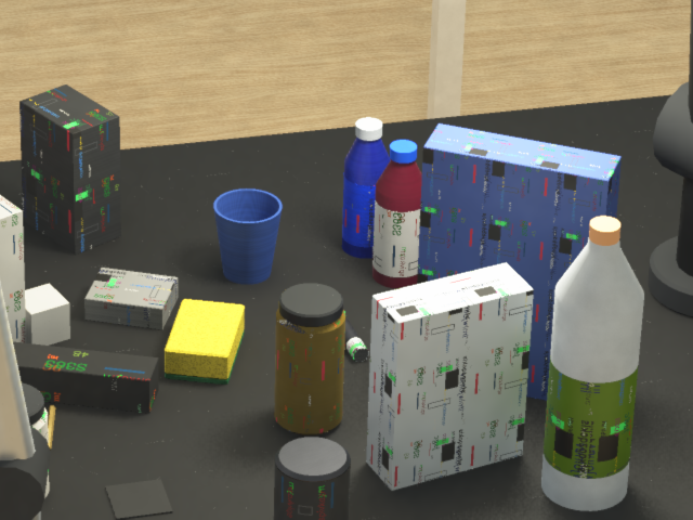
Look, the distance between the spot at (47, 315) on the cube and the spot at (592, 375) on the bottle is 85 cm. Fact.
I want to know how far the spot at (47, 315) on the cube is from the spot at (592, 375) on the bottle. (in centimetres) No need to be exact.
85 cm
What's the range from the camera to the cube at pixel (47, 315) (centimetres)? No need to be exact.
Approximately 450 cm
